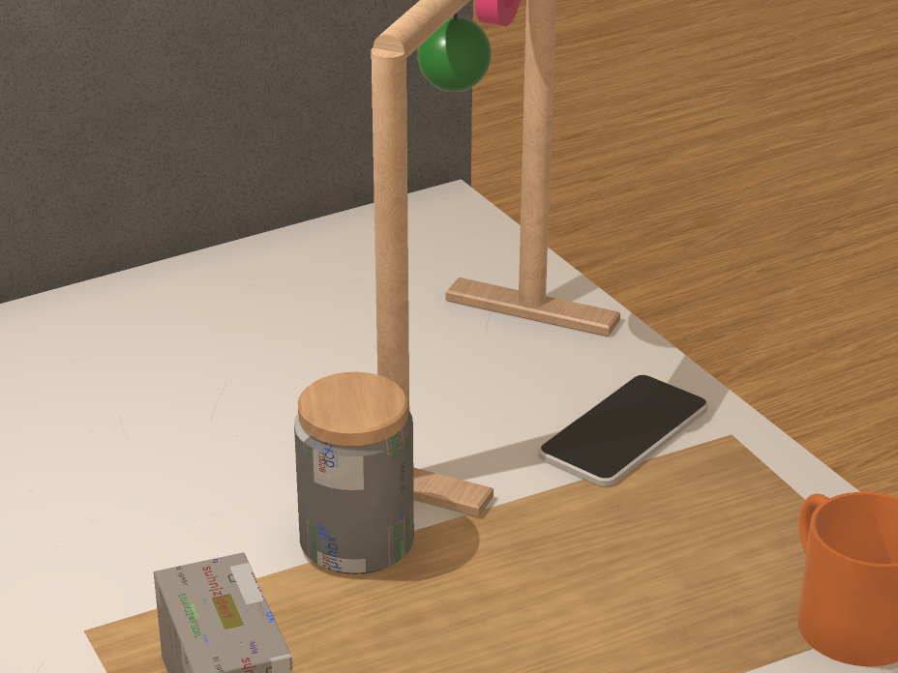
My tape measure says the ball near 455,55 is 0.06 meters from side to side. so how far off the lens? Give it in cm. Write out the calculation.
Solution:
Actual span: about 6.0 cm (given)
Edge pixels: (430, 81), (484, 32)
Span in pixels = sqrt((484 - 430)^2 + (81 - 32)^2) = 73 px
Focal length: about 2010 px
Depth = focal length * actual span / span in pixels = 2010 * 6.0 / 73 = 165.2 cm
